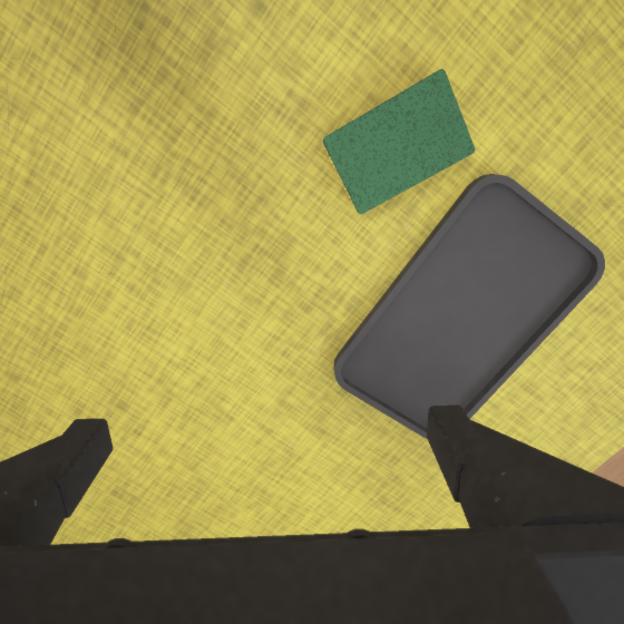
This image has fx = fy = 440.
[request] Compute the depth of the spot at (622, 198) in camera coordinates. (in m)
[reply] ~0.387 metres
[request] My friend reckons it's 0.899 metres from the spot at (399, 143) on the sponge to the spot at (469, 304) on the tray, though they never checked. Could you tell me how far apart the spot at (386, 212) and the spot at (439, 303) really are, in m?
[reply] ~0.102 metres
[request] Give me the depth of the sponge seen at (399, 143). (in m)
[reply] ~0.344 metres
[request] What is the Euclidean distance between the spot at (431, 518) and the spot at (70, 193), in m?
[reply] ~0.513 metres
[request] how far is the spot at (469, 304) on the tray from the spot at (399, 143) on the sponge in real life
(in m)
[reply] ~0.168 metres
